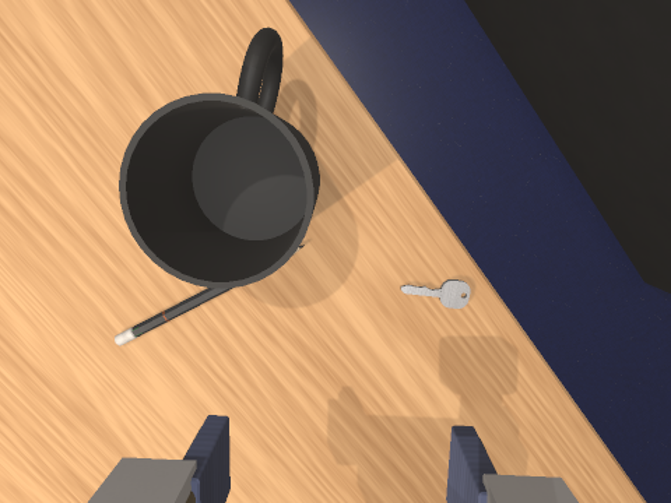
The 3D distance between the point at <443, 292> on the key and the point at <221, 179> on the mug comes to 162 mm.
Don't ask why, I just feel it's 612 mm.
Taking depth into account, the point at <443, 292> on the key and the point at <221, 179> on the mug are 162 mm apart.
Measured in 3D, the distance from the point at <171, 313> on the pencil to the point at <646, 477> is 1357 mm.
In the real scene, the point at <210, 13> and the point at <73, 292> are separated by 202 mm, point to point.
